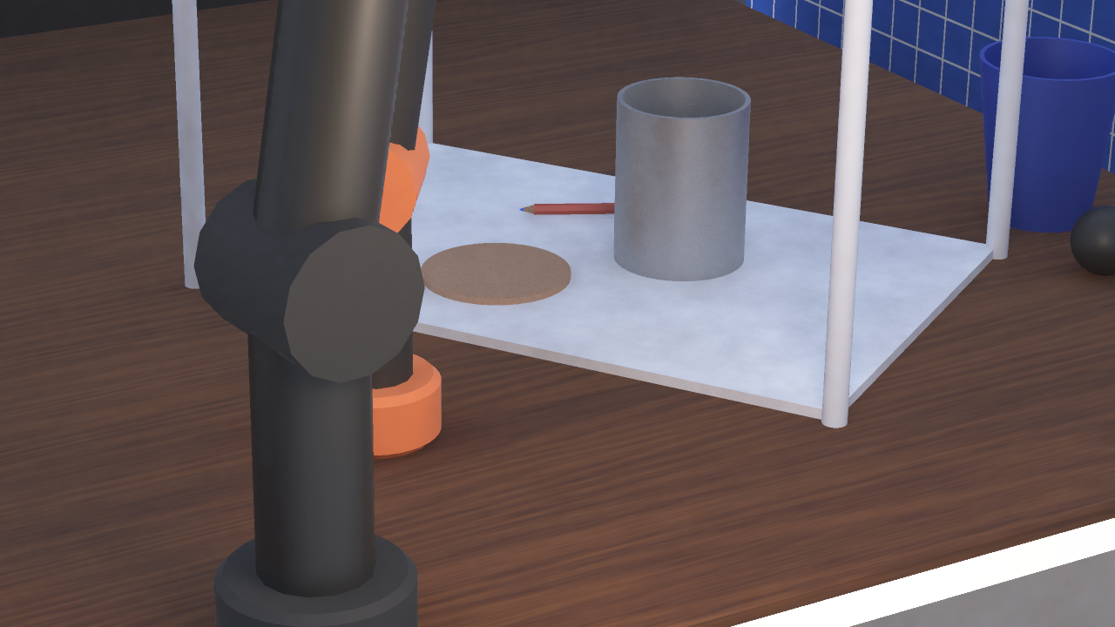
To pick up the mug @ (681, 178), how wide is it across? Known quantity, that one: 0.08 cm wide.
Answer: That 0.08 cm doesn't fit this picture. I'd estimate 0.08m.
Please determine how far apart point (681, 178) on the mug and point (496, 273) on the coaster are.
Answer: 0.13m
